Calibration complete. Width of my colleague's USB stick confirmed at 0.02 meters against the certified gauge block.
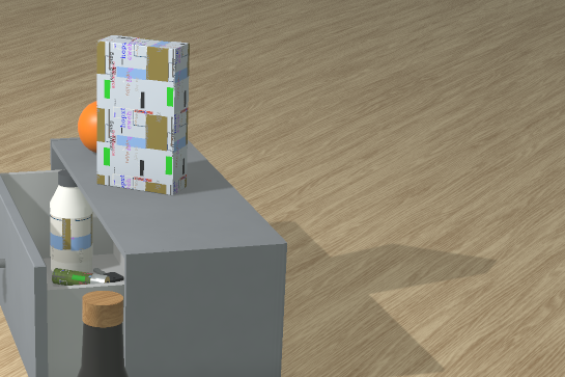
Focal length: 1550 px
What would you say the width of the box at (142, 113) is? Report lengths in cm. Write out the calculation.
Distance ≈ 161.6 cm
Endpoints: (97, 114), (187, 116)
Size in pixels = √((187 - 97)² + (116 - 114)²) = 90 px
True size = distance × size in pixels / focal length = 161.6 × 90 / 1550 = 9.4 cm
